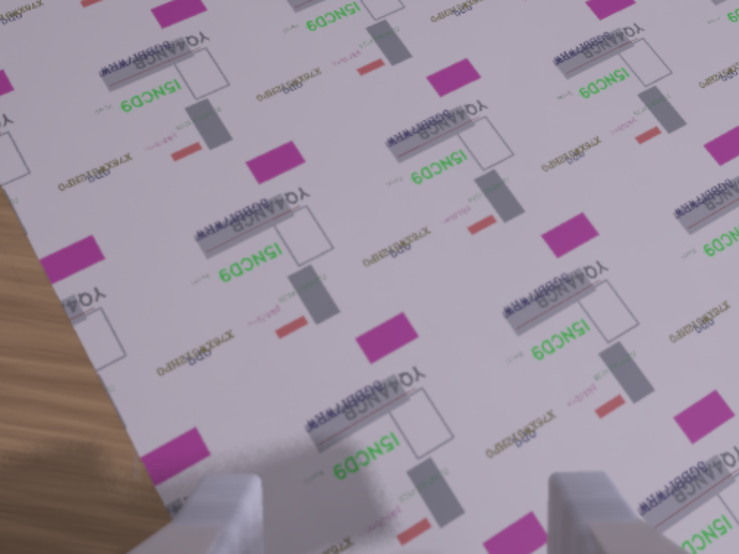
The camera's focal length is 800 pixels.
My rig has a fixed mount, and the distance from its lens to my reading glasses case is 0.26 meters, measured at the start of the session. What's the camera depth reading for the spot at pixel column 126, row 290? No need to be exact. 0.18 meters
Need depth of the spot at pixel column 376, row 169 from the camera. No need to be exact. 0.2 meters
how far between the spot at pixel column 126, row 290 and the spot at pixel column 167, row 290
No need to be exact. 0.01 meters
